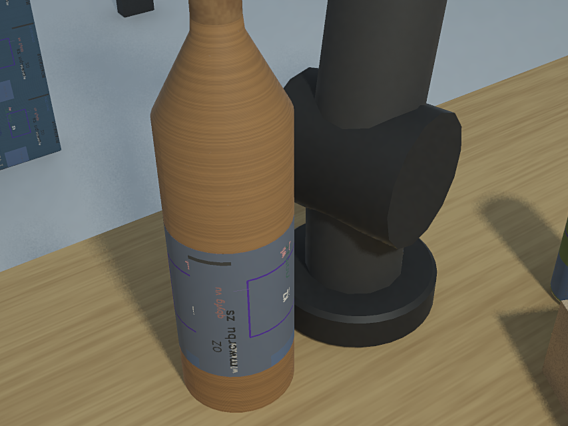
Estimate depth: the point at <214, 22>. 435mm
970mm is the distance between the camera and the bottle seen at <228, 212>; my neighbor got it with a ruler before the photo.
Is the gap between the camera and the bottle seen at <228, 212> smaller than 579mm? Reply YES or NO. NO
